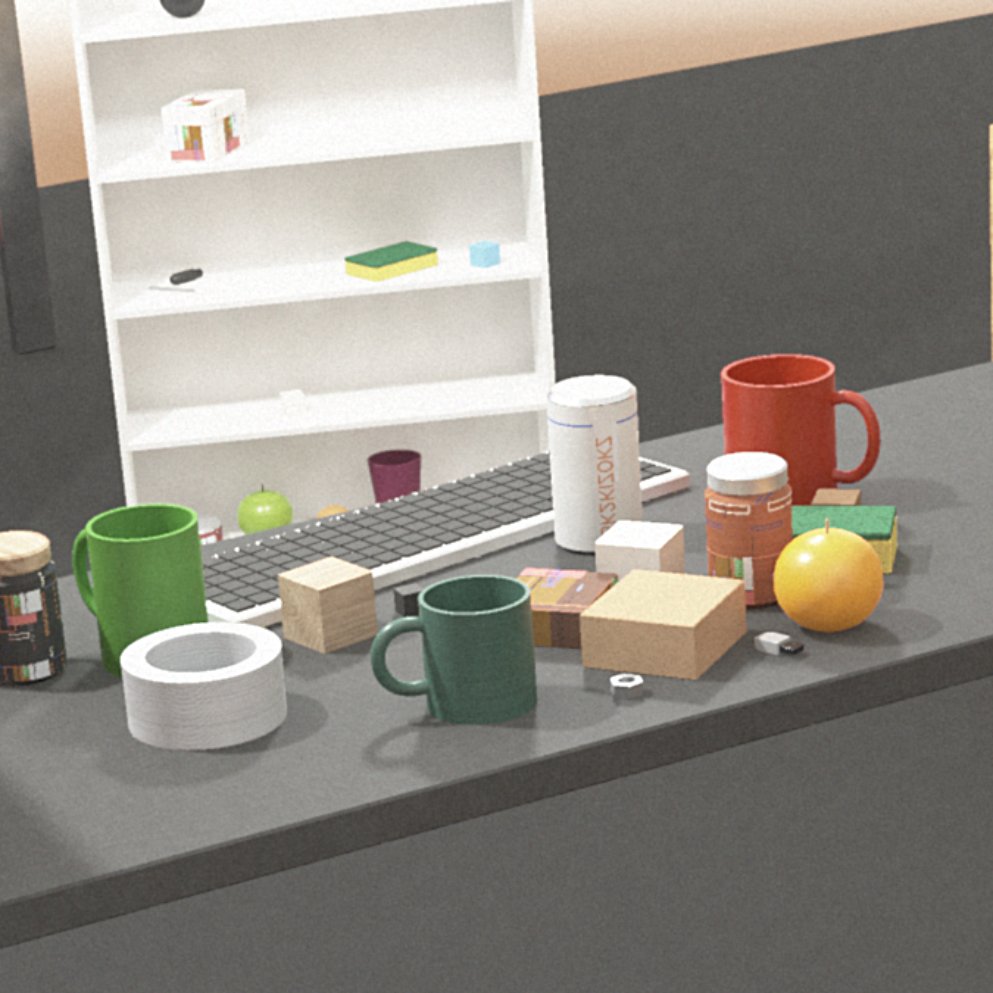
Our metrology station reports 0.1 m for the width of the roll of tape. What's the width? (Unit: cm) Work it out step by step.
Real size ~ 10.0 cm (given)
So the width is 10.0 cm.
